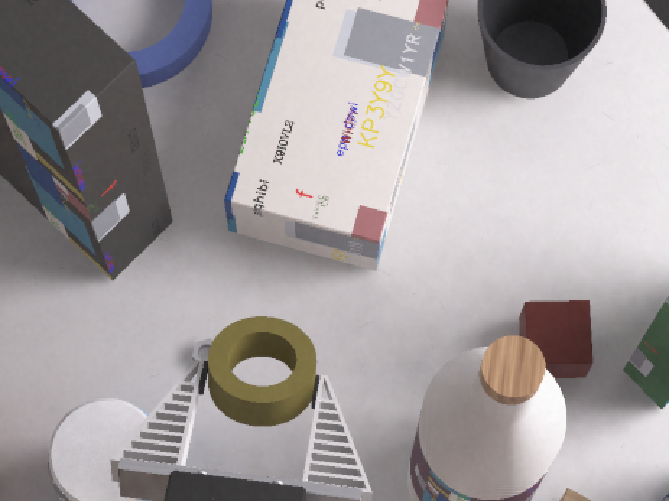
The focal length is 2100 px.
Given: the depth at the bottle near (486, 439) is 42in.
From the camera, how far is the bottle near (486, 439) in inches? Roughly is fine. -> 42
